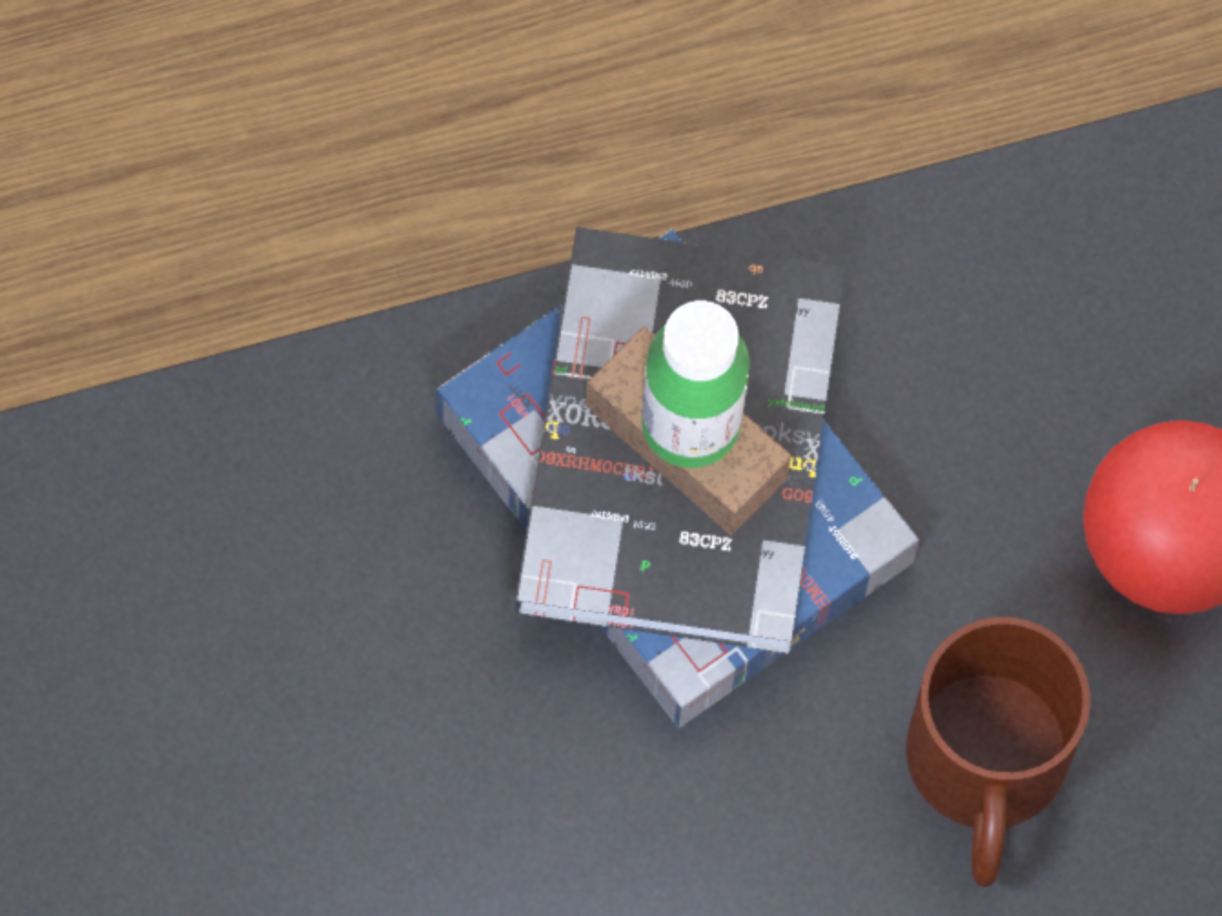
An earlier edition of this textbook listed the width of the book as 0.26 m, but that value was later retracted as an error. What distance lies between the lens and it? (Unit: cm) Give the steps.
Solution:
Actual size ≈ 11.9 cm
Edge pixels: (546, 419), (816, 459)
Size in the image = sqrt((816 - 546)^2 + (459 - 419)^2) = 273 px
Focal length ≈ 5160 px
Depth = focal length * actual size / size in the image = 5160 * 11.9 / 273 = 224.9 cm
